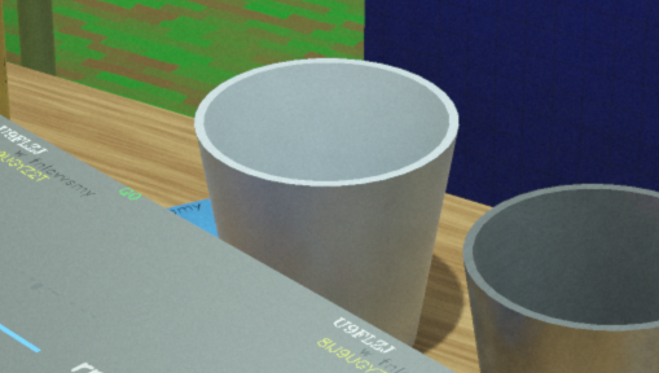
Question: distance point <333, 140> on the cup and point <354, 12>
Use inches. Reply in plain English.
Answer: Around 67.4 in, point to point.

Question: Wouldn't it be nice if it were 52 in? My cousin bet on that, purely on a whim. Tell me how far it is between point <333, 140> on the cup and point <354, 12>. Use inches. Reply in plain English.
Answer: My estimate is 67.4 in.

